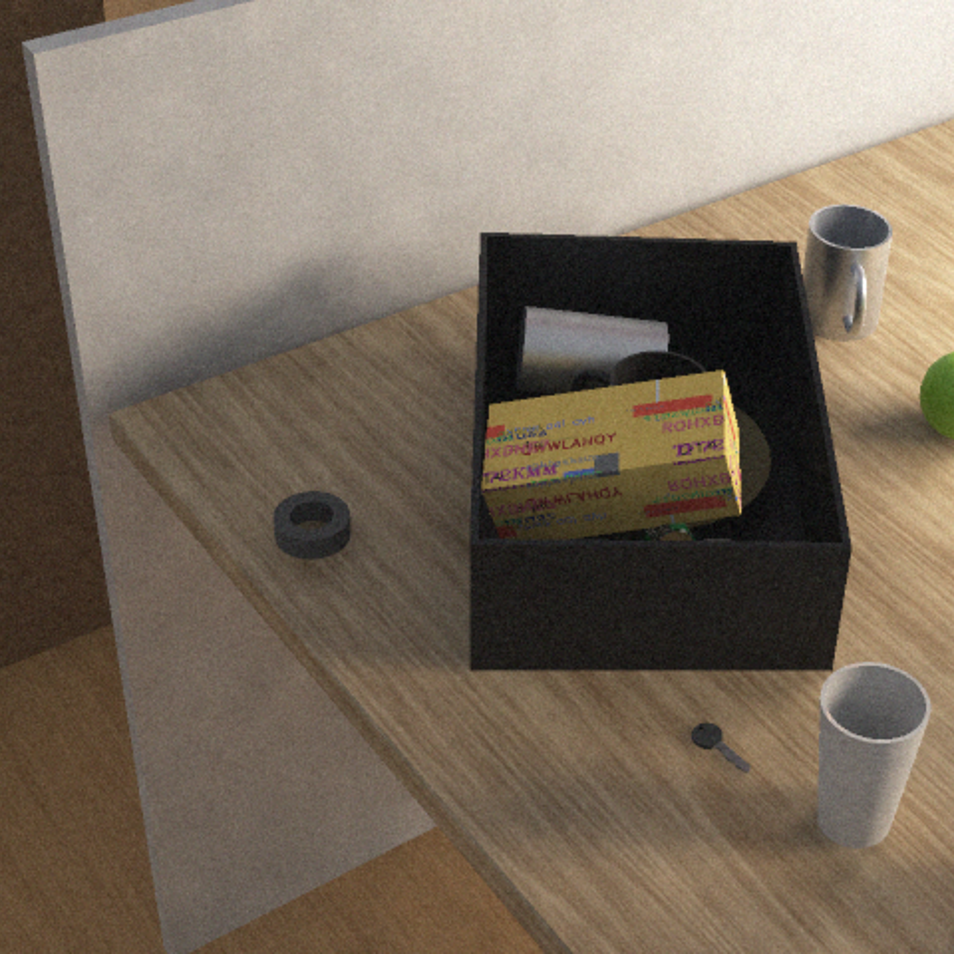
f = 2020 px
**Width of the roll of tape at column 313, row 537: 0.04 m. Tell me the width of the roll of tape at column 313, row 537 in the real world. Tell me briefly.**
Using the given value, 0.04 m.

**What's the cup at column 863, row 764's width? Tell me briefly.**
0.05 m

